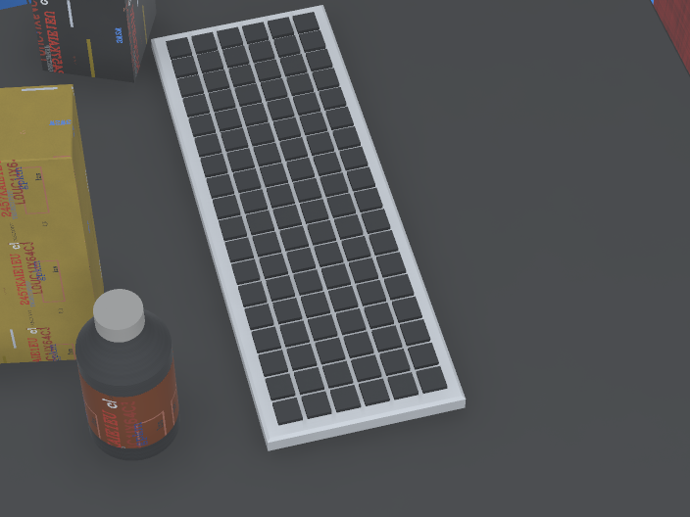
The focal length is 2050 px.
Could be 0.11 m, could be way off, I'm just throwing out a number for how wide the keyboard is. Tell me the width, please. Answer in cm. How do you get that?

Distance ≈ 139.1 cm
Edge pixels: (211, 251), (392, 199)
Size in pixels = √((392 − 211)² + (251 − 199)²) = 188 px
True size = distance × size in pixels / focal length = 139.1 × 188 / 2050 = 12.8 cm
